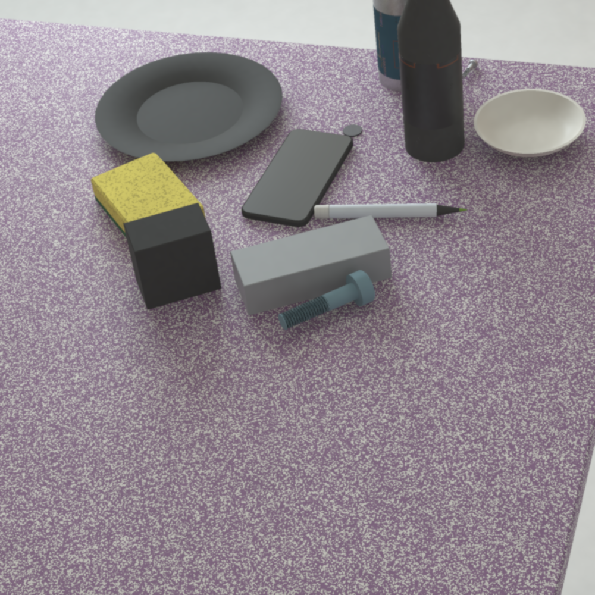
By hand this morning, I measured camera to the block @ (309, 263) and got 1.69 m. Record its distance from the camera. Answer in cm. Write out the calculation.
Distance from the camera ≈ 169.0 cm (as stated)
There's nothing to calculate: the depth is 169.0 cm.
